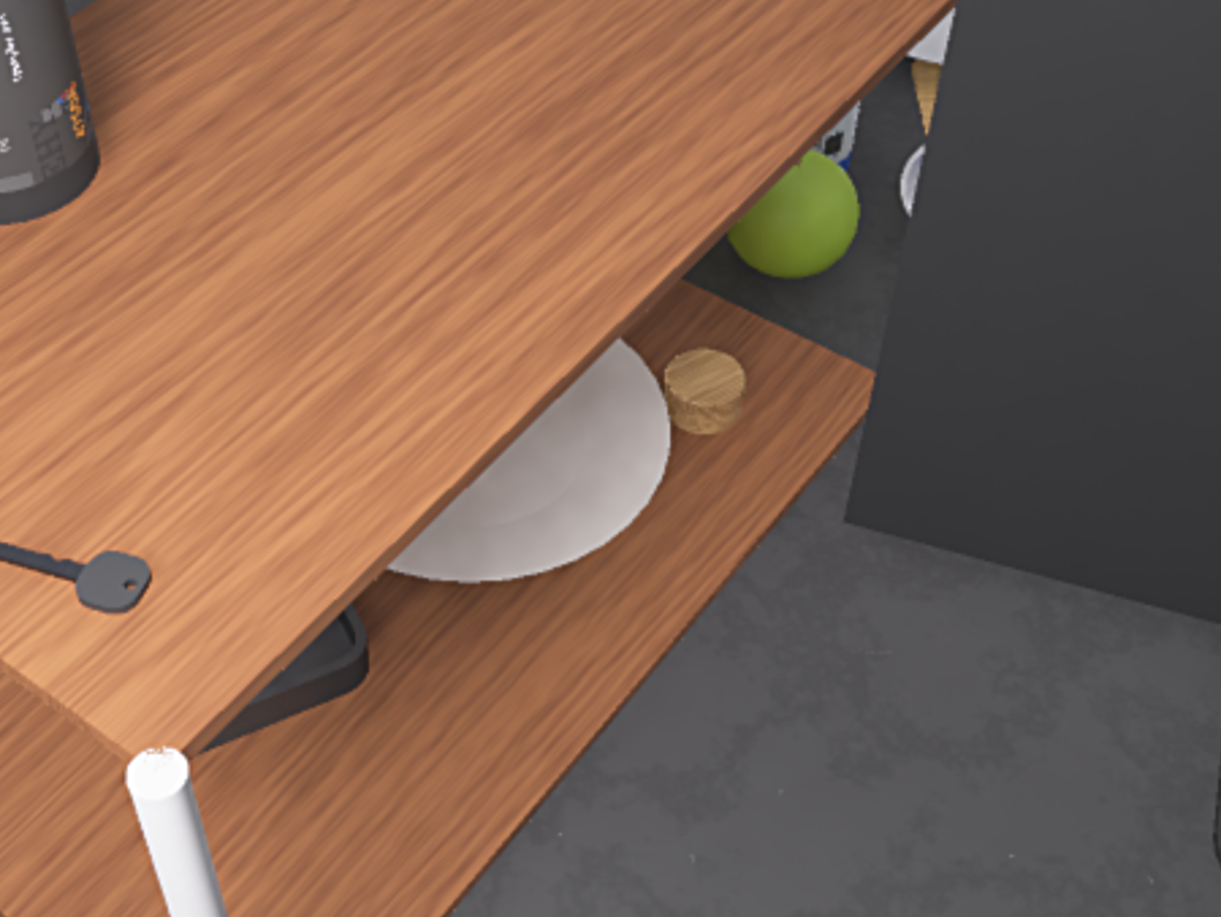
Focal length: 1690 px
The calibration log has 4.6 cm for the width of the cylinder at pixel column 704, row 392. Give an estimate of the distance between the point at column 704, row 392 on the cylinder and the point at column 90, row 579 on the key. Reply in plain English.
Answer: Straight-line distance, the point at column 704, row 392 on the cylinder to the point at column 90, row 579 on the key: 51.9 cm.
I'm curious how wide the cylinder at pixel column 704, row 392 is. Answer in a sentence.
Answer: Measured across, the cylinder at pixel column 704, row 392 comes to 4.6 cm.
